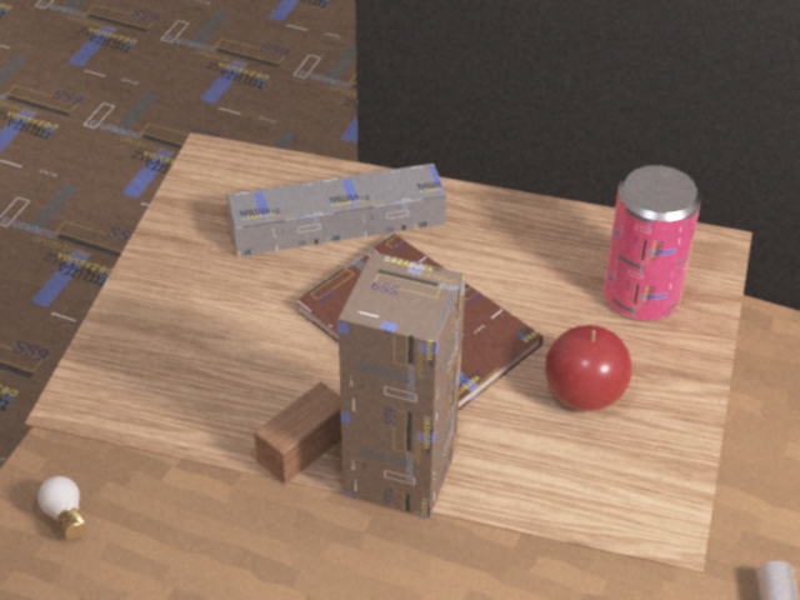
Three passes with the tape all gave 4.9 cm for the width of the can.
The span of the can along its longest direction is 10 cm.
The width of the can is 4.9 cm.
